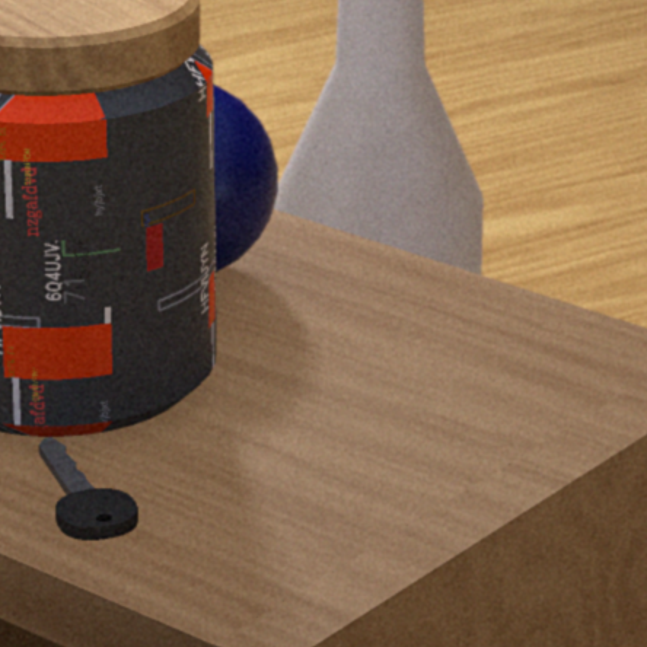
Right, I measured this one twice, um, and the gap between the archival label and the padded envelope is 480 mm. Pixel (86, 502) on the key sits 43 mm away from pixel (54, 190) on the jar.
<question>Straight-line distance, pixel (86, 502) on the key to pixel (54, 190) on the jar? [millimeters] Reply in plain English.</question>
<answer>It's 43 mm.</answer>
